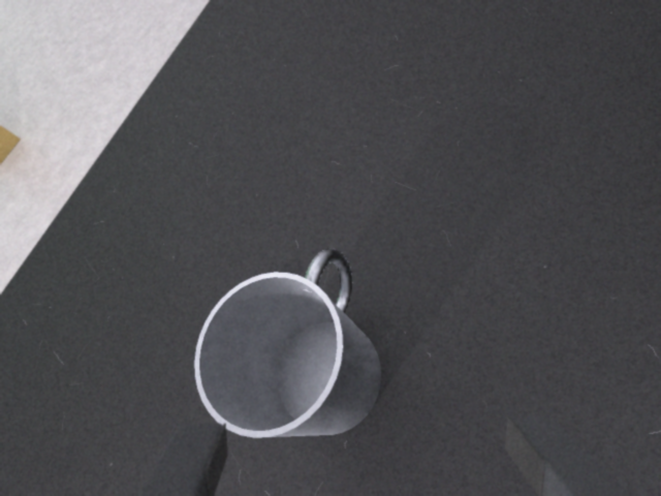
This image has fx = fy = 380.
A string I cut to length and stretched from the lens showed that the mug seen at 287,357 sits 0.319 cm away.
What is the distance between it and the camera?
That 0.319 cm doesn't fit this picture. I'd estimate 0.319 meters.
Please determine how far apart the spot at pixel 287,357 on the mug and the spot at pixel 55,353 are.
about 0.271 meters
